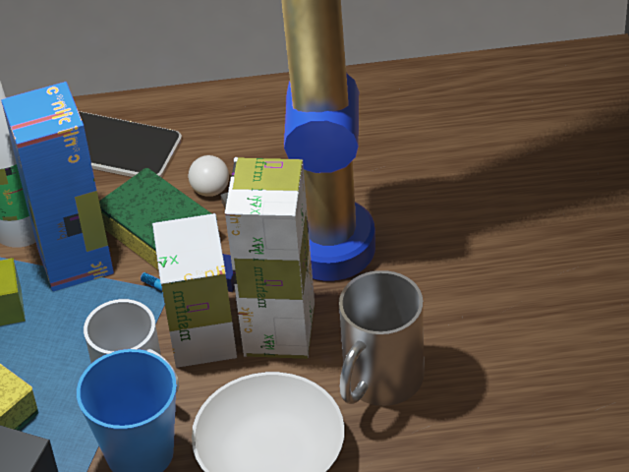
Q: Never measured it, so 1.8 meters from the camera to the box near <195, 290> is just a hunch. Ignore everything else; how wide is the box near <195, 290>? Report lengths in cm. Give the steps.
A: Distance ≈ 168.8 cm
Edge pixels: (163, 295), (227, 285)
Size in pixels = sqrt((227 - 163)^2 + (295 - 285)^2) = 65 px
Focal length ≈ 1820 px
Actual size = distance * size in pixels / focal length = 168.8 * 65 / 1820 = 6.0 cm
